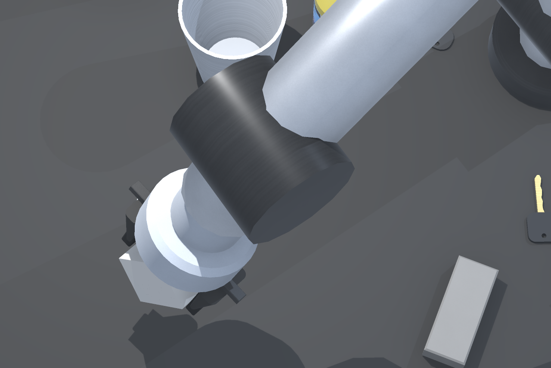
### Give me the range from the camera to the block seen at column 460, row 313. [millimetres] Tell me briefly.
1216 mm.

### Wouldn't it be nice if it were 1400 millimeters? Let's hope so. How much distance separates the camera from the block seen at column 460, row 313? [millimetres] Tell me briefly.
Roughly 1216 mm.

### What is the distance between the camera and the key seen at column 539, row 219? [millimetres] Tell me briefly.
It's roughly 1262 mm from the lens.

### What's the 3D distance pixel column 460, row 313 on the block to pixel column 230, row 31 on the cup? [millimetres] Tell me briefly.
The distance is about 315 mm.

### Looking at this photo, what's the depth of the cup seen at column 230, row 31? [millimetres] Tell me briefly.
About 1308 mm from the camera.

